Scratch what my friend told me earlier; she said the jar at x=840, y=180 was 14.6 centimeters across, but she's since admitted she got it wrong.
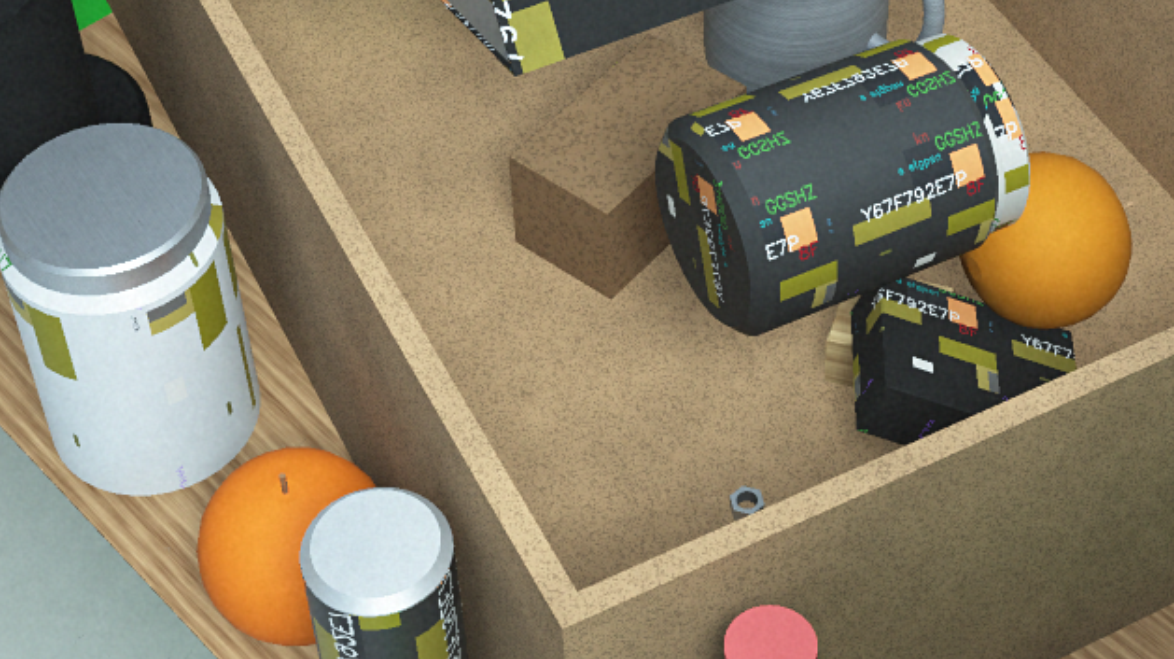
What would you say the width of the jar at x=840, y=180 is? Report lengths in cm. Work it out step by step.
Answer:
Distance from the camera: about 93.4 cm
Edge pixels: (804, 74), (883, 284)
Span in the image = sqrt((883 - 804)^2 + (284 - 74)^2) = 224 px
Focal length: about 2470 px
Physical span = distance from the camera * span in the image / focal length = 93.4 * 224 / 2470 = 8.5 cm
